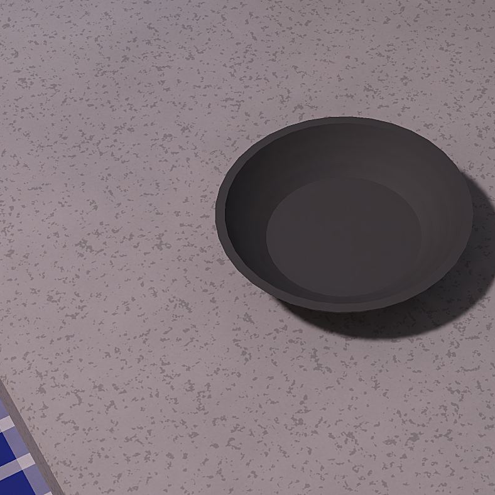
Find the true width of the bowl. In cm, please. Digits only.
7.8

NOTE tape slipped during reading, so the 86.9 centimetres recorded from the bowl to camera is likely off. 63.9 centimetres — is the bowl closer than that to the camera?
yep

